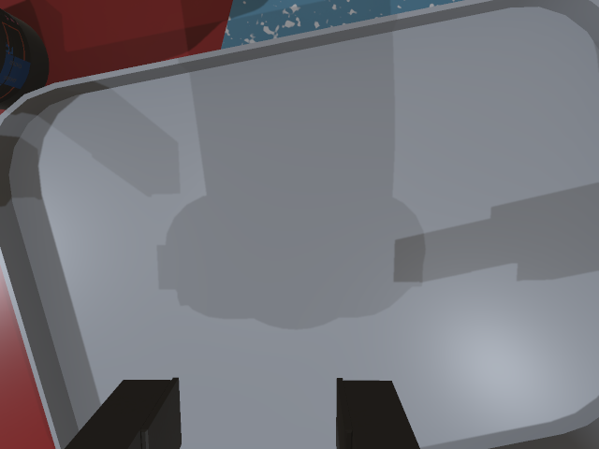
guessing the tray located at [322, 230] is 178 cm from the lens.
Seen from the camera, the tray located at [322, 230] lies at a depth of 21 cm.
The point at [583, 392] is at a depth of 23 cm.
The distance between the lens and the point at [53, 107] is 20 cm.
